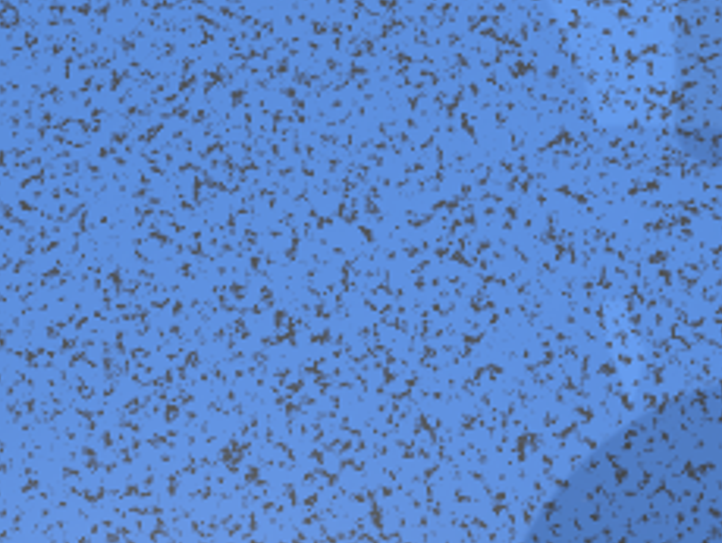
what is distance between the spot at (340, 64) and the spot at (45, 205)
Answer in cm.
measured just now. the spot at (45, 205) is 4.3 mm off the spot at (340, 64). That 4.3 mm doesn't fit this picture. I'd estimate 4.3 cm.
